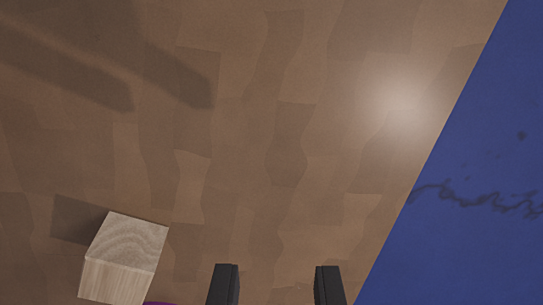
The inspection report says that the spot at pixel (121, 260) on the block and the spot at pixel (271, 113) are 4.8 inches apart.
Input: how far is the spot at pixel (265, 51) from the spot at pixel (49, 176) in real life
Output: 6 inches
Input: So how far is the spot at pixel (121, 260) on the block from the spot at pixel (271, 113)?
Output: 4.8 inches
